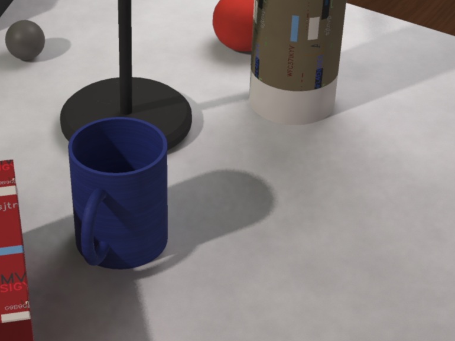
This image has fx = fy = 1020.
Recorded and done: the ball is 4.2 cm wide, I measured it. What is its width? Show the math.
Actual span = 4.2 cm (from the question)
So the width is 4.2 cm.
